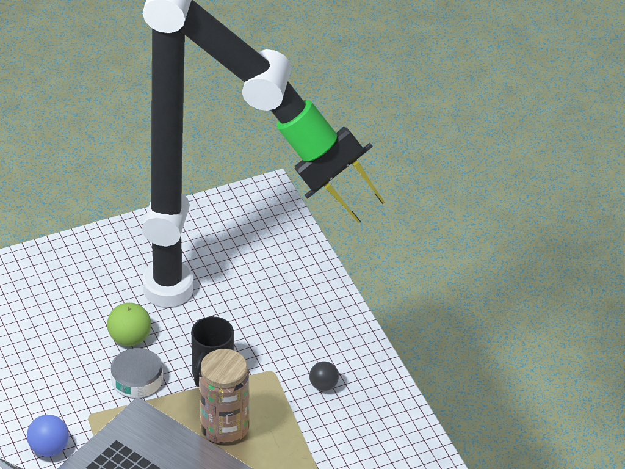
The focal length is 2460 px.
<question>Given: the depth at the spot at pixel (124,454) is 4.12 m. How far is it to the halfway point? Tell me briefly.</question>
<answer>That comes to 2.06 m.</answer>
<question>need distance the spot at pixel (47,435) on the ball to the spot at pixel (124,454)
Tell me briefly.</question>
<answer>0.13 m</answer>
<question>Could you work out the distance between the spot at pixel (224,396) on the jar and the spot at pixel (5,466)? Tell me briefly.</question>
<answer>0.4 m</answer>
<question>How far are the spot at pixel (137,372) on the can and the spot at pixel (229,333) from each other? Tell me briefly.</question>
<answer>Straight line: 0.17 m.</answer>
